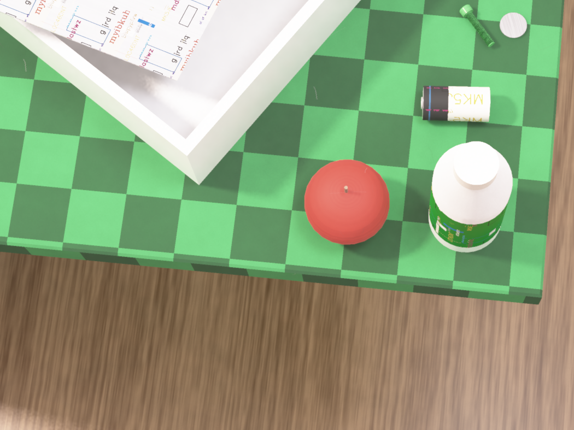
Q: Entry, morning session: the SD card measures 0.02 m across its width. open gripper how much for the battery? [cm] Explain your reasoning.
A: Depth ≈ 115.3 cm
Edges: (455, 120), (456, 86)
Size in the image = √((456 - 455)² + (120 - 86)²) = 34 px
Focal length ≈ 1540 px
True size = depth × size in the image / focal length = 115.3 × 34 / 1540 = 2.5 cm
